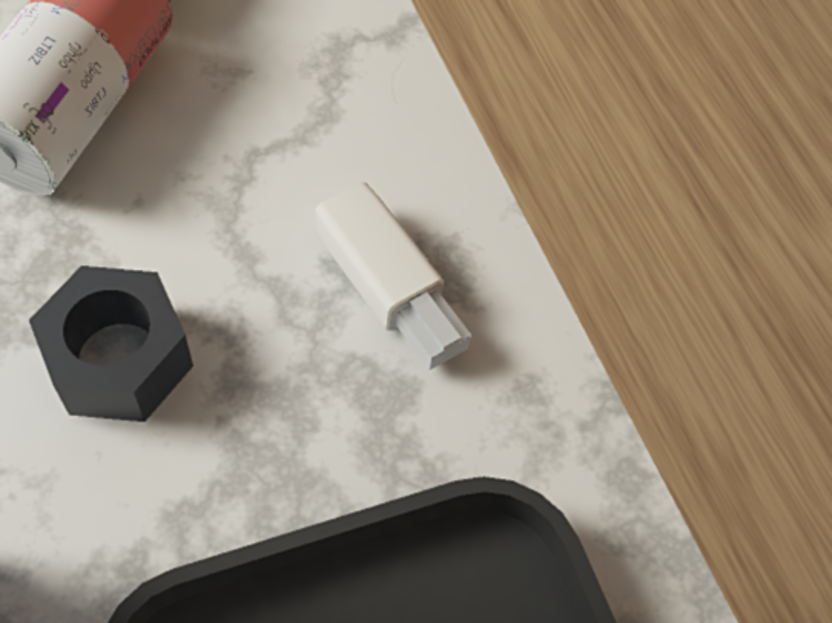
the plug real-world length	0.051 metres
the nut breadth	0.032 metres
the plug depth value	0.263 metres
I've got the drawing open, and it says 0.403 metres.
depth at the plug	0.403 metres
